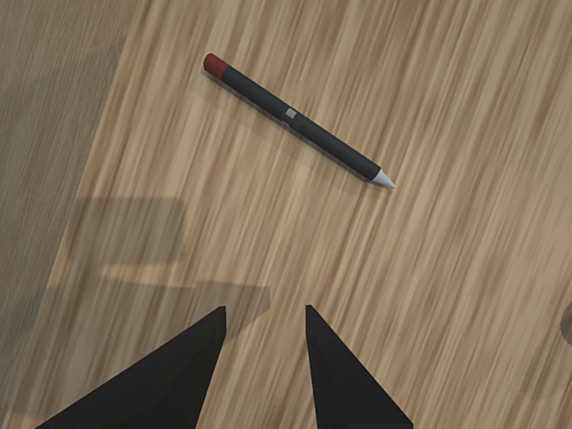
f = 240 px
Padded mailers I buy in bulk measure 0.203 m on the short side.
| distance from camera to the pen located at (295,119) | 0.149 m |
